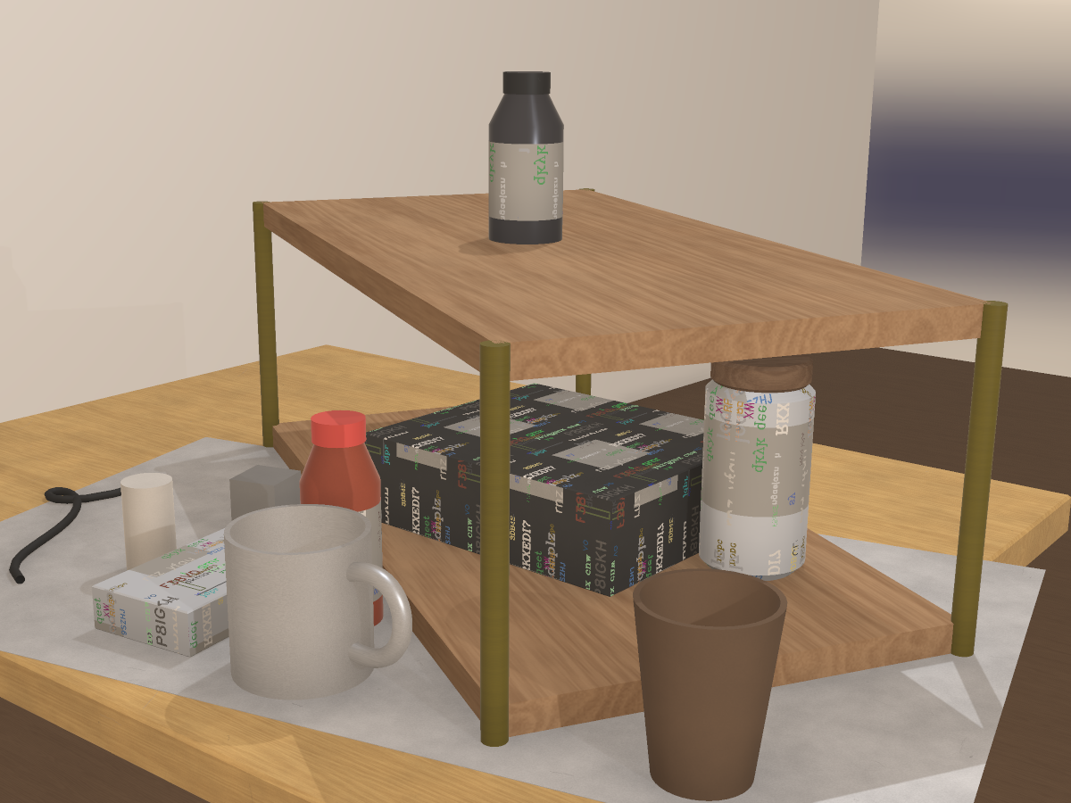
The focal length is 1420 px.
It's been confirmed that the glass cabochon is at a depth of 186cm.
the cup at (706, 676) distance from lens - 60cm
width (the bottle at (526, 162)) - 5cm
